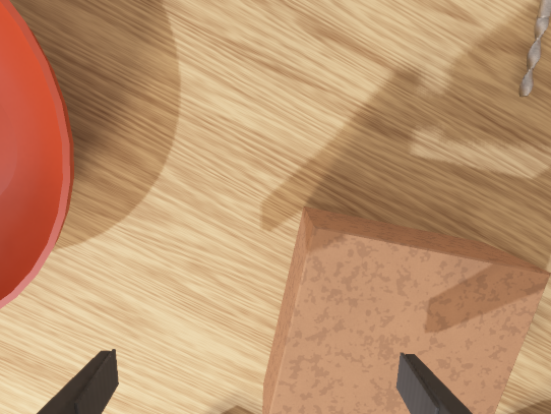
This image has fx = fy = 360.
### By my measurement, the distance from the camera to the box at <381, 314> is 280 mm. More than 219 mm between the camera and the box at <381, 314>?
Yep

